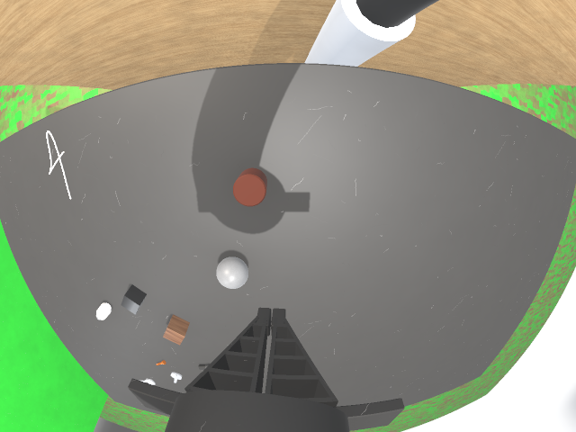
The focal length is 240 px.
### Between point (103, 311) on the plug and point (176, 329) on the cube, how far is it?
0.149 m

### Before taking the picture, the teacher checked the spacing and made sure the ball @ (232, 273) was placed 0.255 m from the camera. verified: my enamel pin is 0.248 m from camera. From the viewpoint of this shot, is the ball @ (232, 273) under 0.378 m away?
yes

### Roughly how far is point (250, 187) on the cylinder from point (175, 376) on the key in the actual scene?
0.456 m

